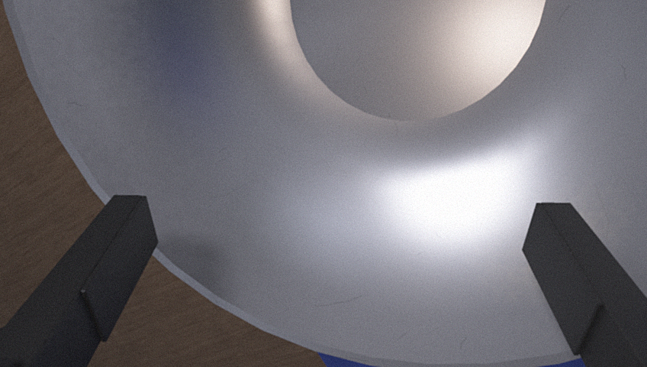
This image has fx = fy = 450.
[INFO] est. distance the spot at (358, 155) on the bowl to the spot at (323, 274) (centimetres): 4.1
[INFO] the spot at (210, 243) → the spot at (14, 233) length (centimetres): 145.8
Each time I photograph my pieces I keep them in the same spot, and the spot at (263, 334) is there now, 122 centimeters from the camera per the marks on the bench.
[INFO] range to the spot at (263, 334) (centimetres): 122
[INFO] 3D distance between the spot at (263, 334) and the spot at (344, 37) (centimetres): 118.2
